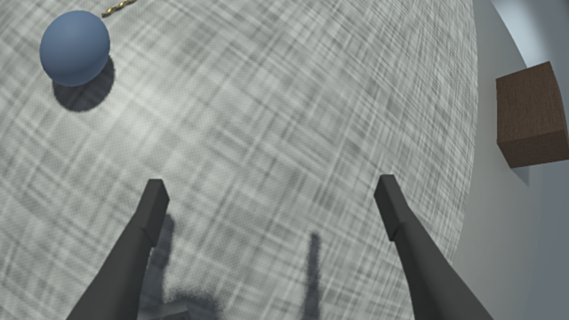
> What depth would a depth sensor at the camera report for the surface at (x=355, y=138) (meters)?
0.201
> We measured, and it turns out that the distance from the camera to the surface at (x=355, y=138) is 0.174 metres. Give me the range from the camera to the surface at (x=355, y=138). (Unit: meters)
0.174
